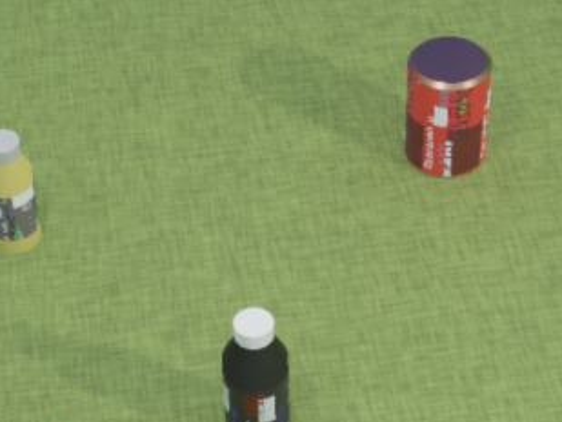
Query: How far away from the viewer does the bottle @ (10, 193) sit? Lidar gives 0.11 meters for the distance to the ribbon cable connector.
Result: Around 1.6 meters.
